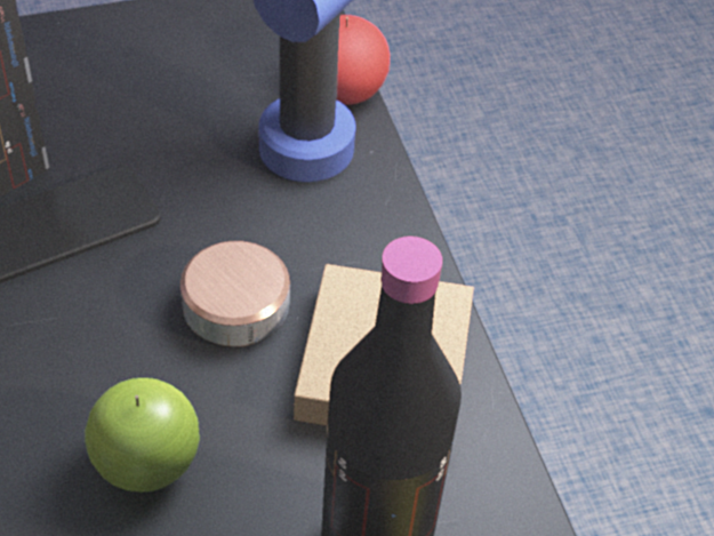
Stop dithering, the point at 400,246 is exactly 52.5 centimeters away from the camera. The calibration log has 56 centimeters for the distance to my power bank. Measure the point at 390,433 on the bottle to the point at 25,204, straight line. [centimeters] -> 40.2 cm
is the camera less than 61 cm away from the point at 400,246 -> Yes
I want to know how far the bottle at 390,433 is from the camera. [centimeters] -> 57 cm
